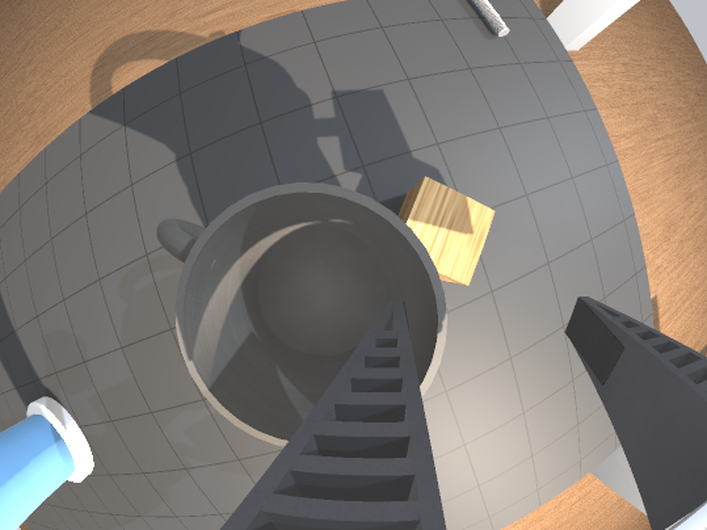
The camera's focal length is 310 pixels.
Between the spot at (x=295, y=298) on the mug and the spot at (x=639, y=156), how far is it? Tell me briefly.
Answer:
About 195.9 cm, straight-line.
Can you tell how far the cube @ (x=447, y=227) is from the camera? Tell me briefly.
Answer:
It's 15 cm away.
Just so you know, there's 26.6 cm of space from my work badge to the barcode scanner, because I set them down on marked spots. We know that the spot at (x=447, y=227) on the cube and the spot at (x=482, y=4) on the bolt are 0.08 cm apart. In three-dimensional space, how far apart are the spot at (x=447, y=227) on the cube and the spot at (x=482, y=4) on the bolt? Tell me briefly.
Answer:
I think there's been a mix-up: it looks like 21.3 cm, not 0.08 cm.
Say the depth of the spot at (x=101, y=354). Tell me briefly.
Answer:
I'd say 18.3 cm.
